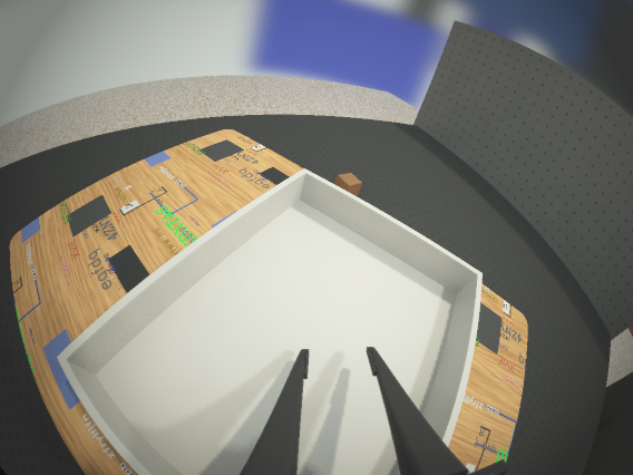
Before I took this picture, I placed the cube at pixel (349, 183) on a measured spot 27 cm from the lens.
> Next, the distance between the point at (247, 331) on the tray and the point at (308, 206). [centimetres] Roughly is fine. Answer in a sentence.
The 3D distance between the point at (247, 331) on the tray and the point at (308, 206) comes to 14 cm.
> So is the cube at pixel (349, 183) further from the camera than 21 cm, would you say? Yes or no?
Yes.
